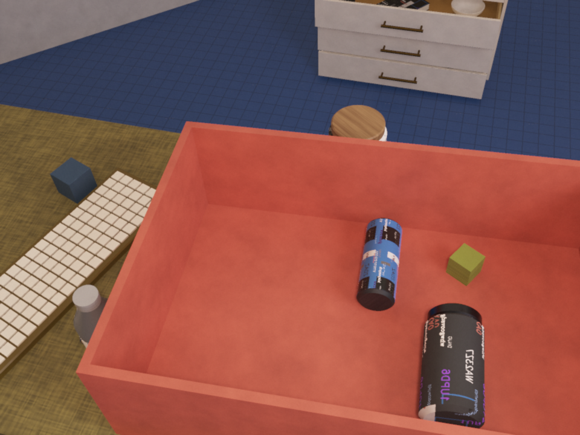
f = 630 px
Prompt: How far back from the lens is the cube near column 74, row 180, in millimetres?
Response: about 1025 millimetres

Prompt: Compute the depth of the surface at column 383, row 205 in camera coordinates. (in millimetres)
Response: about 959 millimetres

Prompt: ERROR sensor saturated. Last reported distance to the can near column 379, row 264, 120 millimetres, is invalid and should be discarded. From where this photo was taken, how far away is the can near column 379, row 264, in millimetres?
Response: about 881 millimetres

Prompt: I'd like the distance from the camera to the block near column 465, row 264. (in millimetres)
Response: about 897 millimetres

